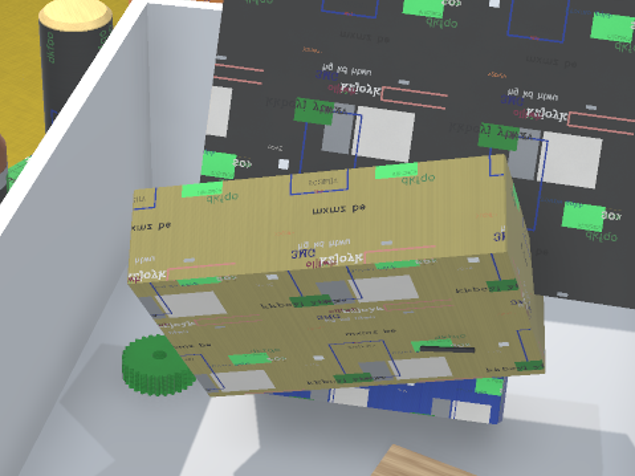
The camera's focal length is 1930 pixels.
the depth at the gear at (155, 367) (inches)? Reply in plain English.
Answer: Estimated at 48 inches.
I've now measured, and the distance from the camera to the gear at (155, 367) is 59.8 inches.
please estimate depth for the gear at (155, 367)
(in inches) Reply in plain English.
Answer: The depth is 59.8 inches.
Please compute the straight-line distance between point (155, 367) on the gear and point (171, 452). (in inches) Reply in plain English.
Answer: 3.5 inches
